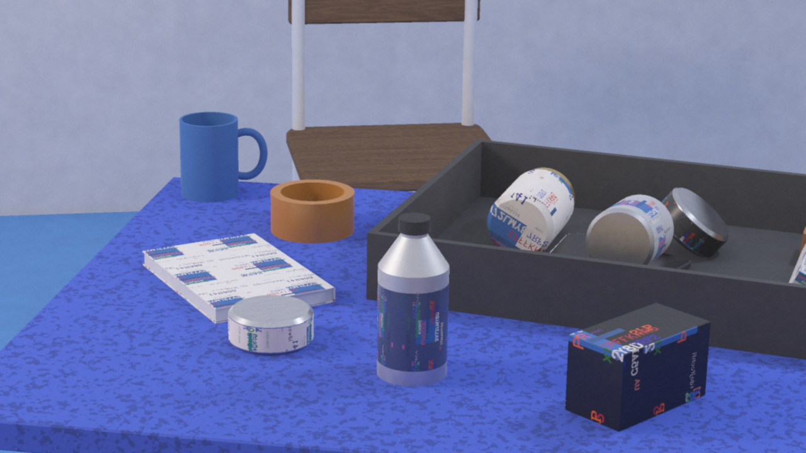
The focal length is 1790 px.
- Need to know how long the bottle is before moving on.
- 16 centimeters
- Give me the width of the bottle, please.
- 7 centimeters
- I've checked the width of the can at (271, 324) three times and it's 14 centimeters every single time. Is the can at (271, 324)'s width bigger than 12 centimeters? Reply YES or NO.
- YES
